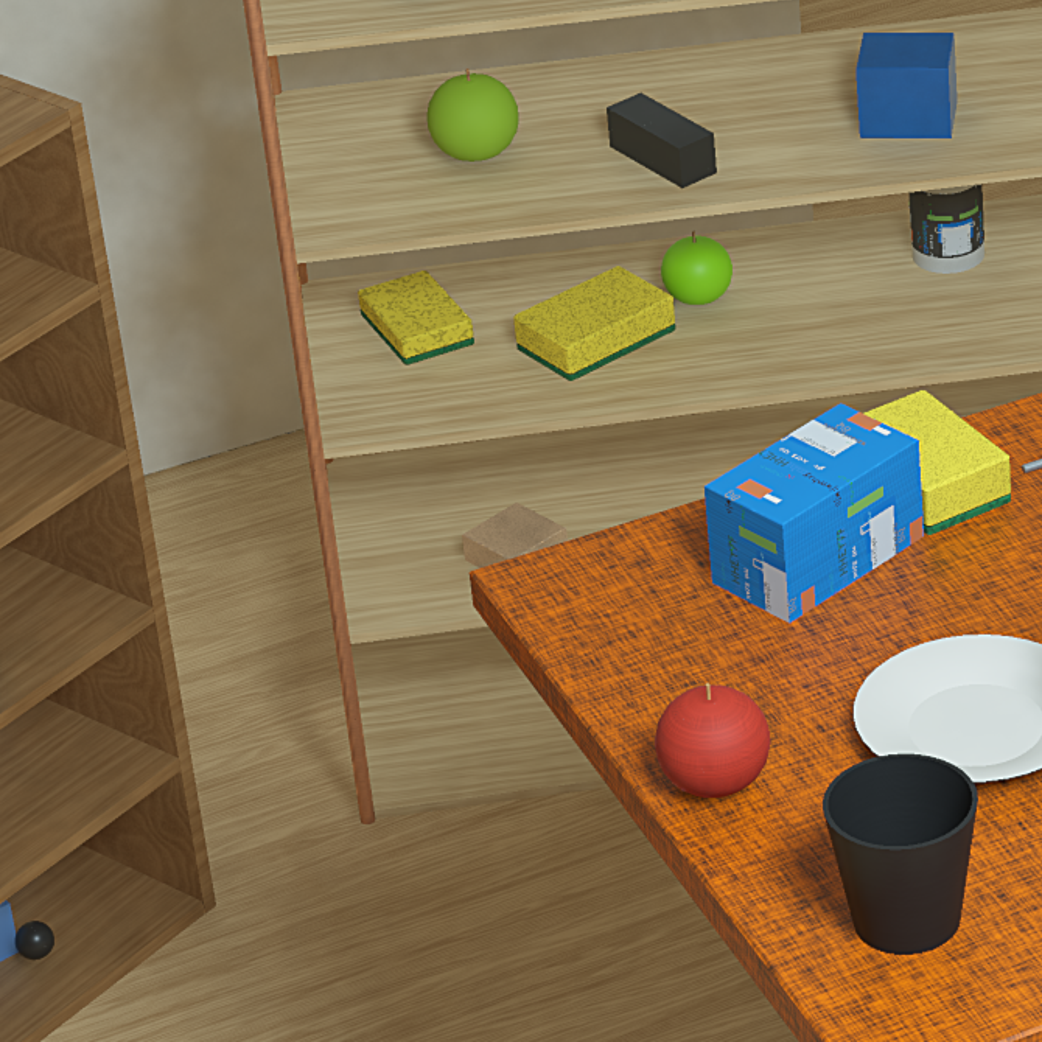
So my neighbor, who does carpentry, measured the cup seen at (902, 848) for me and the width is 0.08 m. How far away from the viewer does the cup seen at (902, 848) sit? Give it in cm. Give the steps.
True size = 8.0 cm (from the question)
Edges: (832, 843), (968, 863)
Size in pixels = √((968 - 832)² + (863 - 843)²) = 137 px
Focal length ≈ 4430 px
Depth = focal length · true size / size in pixels = 4430 · 8.0 / 137 = 258.7 cm
